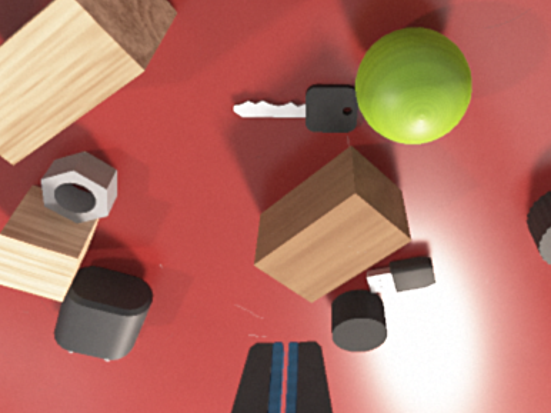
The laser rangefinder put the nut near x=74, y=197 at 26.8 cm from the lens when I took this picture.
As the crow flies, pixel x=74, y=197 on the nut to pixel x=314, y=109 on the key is 12.7 cm.
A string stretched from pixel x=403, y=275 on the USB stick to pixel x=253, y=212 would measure 9 cm.
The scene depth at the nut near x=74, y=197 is 26.8 cm.
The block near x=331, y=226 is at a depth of 23.2 cm.
